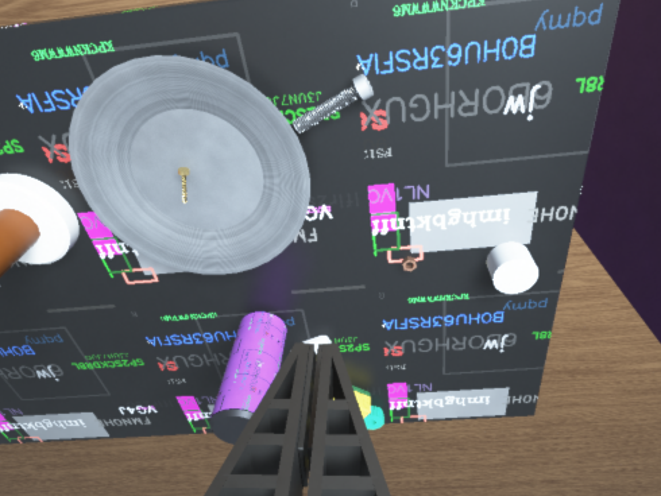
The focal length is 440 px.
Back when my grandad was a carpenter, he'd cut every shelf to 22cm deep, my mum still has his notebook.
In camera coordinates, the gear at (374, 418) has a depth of 57.7cm.
